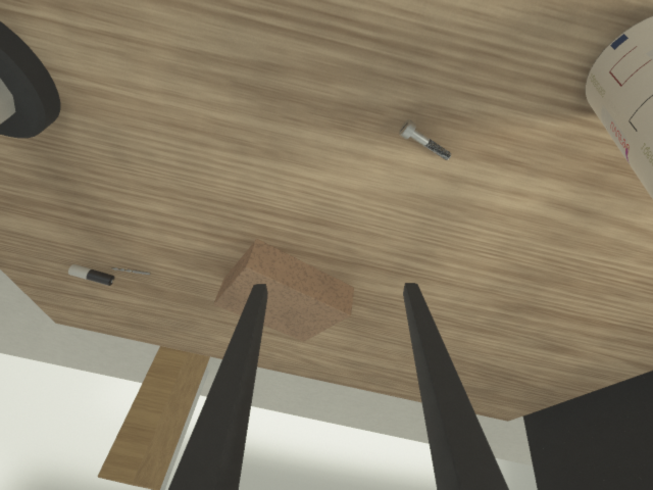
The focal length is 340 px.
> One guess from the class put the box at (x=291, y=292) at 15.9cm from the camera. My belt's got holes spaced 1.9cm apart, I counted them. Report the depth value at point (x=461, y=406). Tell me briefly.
The scene depth at point (x=461, y=406) is 10.8cm.
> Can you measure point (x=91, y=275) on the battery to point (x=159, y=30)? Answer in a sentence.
In the real scene, point (x=91, y=275) on the battery and point (x=159, y=30) are separated by 35cm, point to point.
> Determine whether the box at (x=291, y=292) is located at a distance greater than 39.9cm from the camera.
No.
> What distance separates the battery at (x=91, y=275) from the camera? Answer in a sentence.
The battery at (x=91, y=275) has a depth from the camera of 43.7cm.
